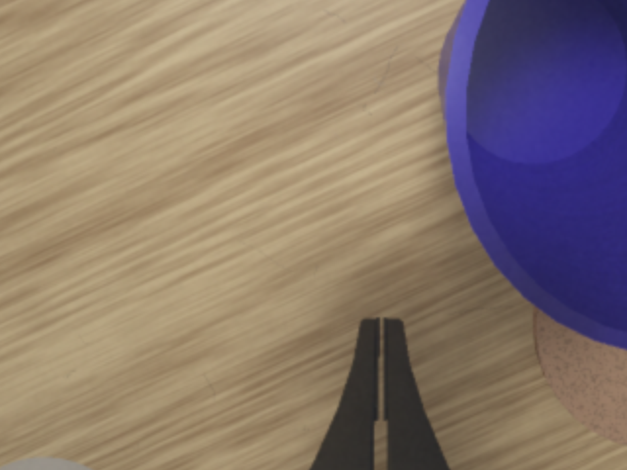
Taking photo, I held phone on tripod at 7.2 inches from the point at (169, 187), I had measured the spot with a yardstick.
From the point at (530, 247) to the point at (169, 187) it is 4.5 inches.
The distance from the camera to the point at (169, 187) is 7.2 inches.
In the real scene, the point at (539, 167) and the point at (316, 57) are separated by 2.9 inches, point to point.
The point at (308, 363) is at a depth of 7.9 inches.
